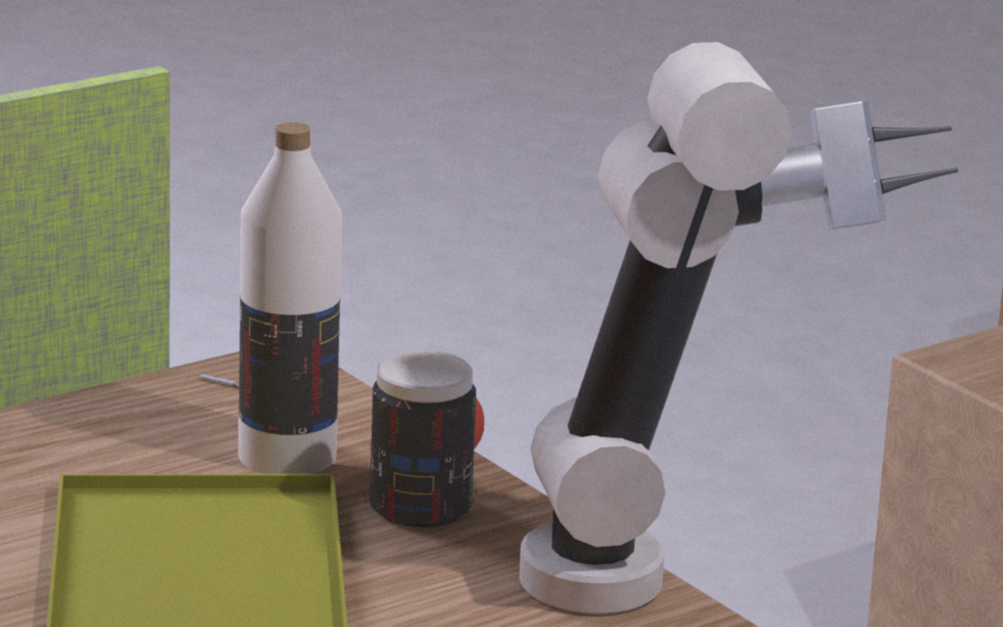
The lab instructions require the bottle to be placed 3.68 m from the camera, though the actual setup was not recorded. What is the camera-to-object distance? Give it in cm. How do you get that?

True size ≈ 8.7 cm
Opposite edges: (239, 297), (339, 298)
Apparent size = √((339 - 239)² + (298 - 297)²) = 100 px
Focal length ≈ 3310 px
Distance from the camera = focal length × true size / apparent size = 3310 × 8.7 / 100 = 288.0 cm
